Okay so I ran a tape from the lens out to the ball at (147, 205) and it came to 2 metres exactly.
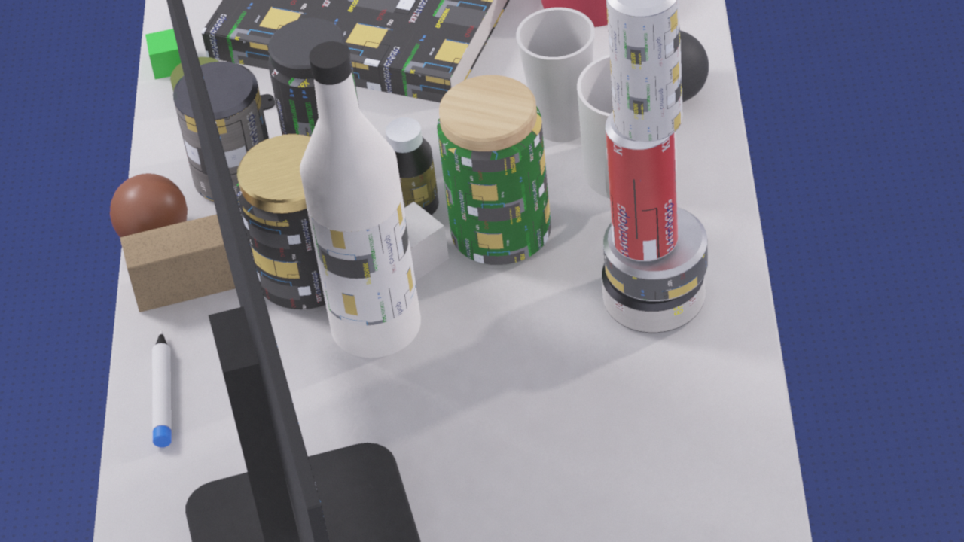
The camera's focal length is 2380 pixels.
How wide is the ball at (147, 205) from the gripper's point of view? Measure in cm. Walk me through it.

Depth = 200.0 cm (your figure)
Edge pixels: (110, 210), (182, 193)
Size in pixels = √((182 - 110)² + (210 - 193)²) = 74 px
True size = depth · size in pixels / focal length = 200.0 · 74 / 2380 = 6.2 cm
